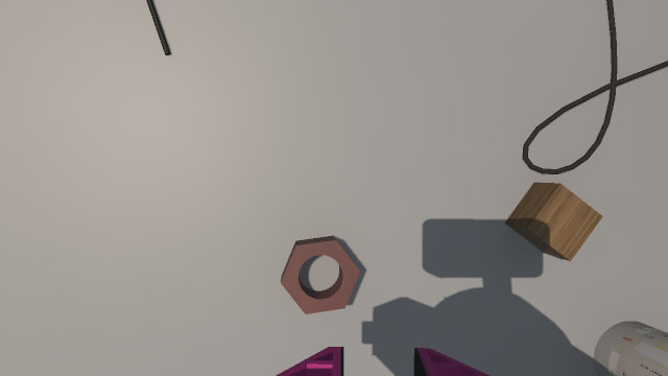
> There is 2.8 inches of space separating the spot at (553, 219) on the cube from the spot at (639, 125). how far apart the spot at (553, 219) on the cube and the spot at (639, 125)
2.8 inches
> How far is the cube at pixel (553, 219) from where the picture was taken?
8.3 inches
